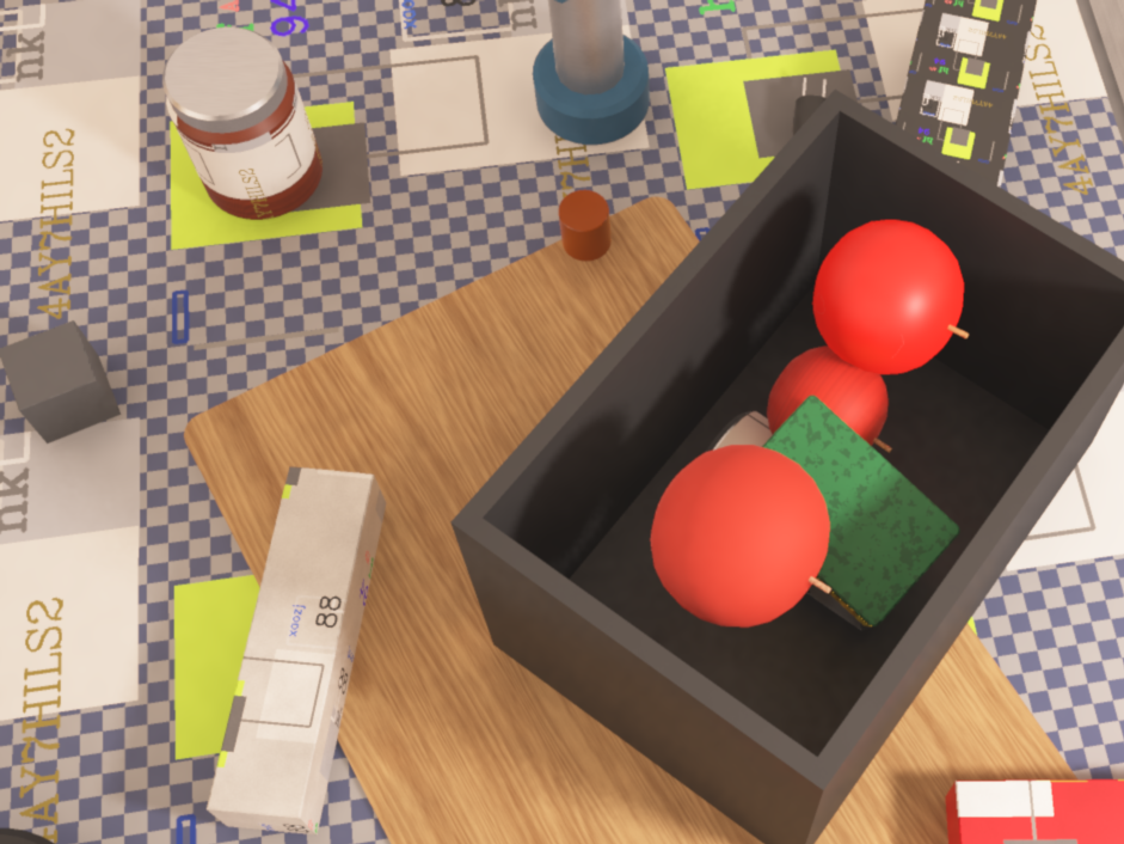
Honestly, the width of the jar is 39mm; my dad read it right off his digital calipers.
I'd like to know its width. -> 39mm.
